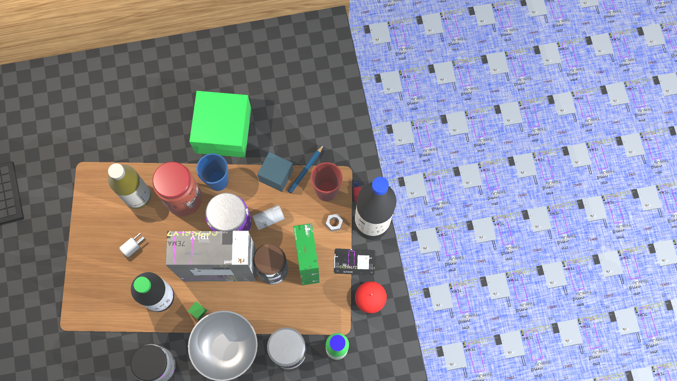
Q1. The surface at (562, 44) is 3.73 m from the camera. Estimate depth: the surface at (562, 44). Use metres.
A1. 3.73 m.

